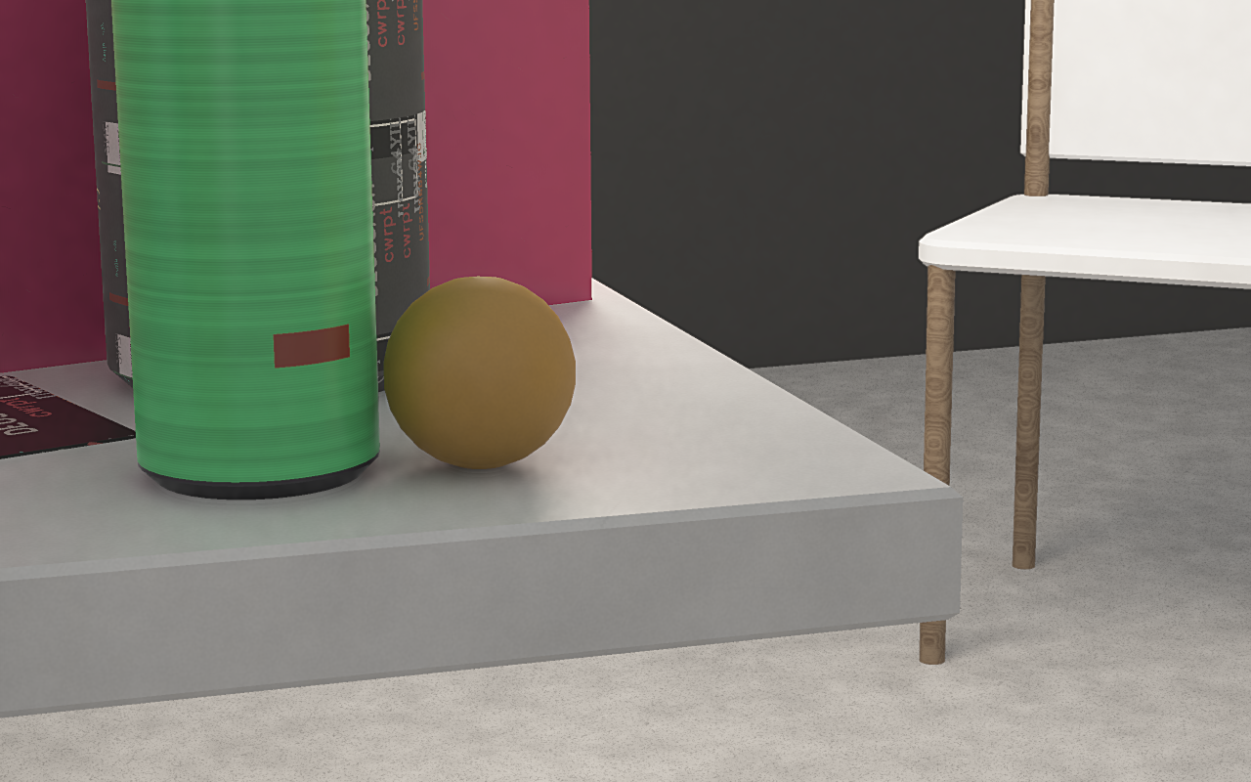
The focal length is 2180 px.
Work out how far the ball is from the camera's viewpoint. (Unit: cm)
46.3 cm.
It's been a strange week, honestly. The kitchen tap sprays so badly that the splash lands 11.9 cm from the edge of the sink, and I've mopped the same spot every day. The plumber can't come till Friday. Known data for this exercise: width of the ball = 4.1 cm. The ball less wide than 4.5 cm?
Yes.
